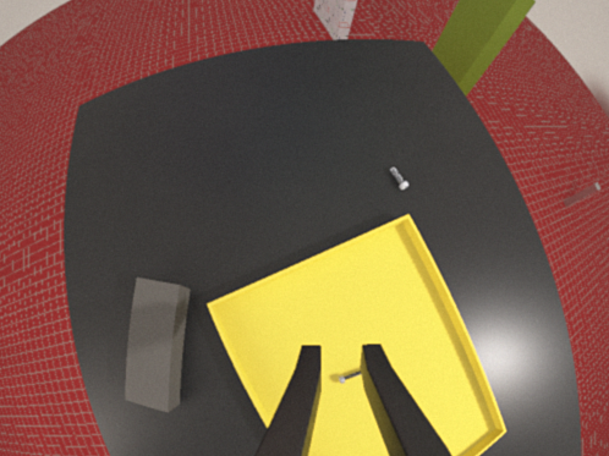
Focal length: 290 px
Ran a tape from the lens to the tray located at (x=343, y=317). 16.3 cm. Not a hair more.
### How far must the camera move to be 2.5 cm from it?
13.8 cm.

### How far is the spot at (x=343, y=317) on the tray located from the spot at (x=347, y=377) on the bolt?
3.6 cm.

